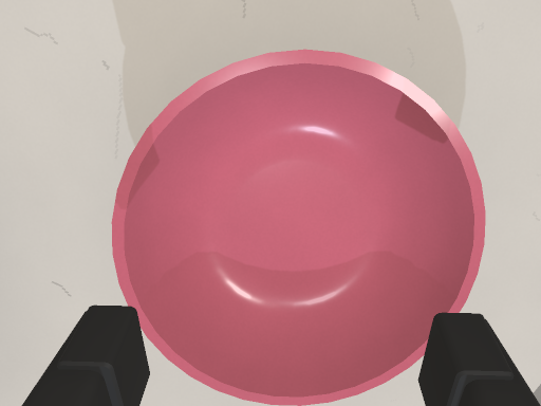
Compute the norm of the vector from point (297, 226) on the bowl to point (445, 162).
46 millimetres
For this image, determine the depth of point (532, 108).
134 millimetres
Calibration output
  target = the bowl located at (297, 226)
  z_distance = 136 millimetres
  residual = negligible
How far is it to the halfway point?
68 millimetres
